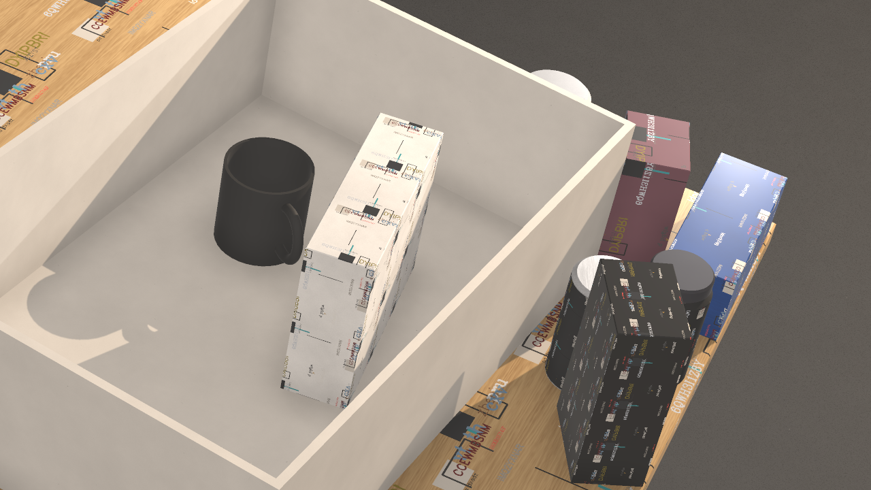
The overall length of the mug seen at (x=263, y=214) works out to 0.12 meters.
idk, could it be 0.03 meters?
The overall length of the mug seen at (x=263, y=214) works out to 0.12 meters.
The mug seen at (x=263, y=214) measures 0.08 meters across.
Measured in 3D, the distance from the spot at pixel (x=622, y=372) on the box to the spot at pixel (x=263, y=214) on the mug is 0.39 meters.
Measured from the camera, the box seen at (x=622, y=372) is 1.78 meters away.
